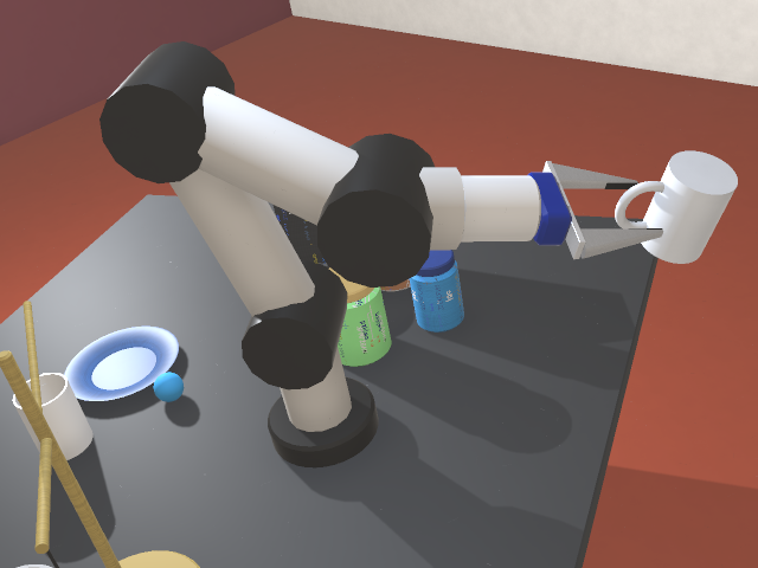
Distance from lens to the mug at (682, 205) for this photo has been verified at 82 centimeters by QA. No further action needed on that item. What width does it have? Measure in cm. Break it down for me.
Depth = 82.0 cm (as stated)
Endpoints: (641, 183), (716, 223)
Size in the image = sqrt((716 - 641)**2 + (223 - 183)**2) = 85 px
Focal length ~ 880 px
True size = depth * size in the image / focal length = 82.0 * 85 / 880 = 7.9 cm
